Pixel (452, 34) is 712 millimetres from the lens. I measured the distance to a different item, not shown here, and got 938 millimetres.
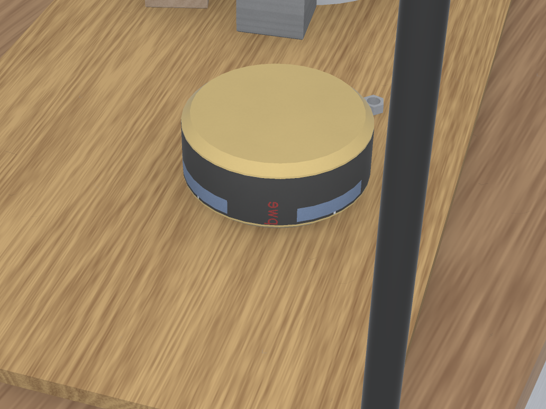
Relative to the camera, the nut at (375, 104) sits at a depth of 650 millimetres.
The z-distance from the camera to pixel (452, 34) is 712 millimetres.
